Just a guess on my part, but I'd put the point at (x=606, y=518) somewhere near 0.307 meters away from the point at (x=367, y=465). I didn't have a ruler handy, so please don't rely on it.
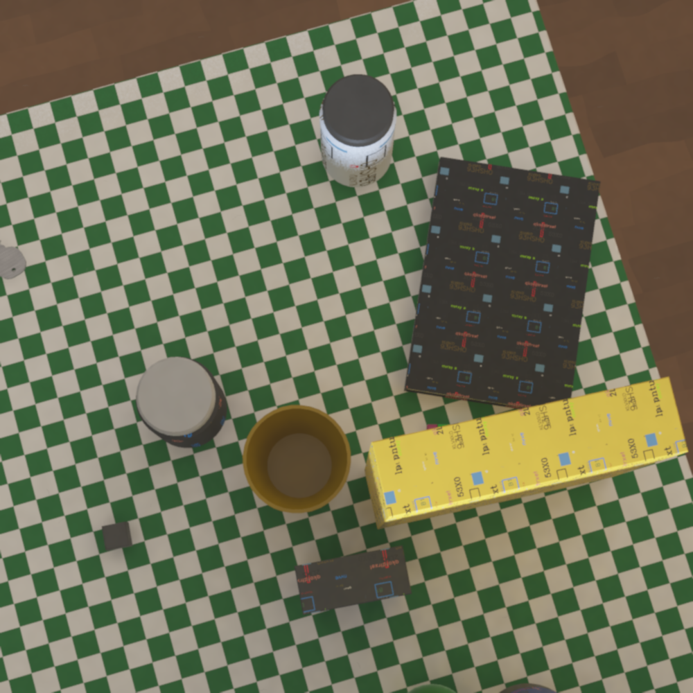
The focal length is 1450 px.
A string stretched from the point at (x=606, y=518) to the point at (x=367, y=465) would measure 0.241 meters.
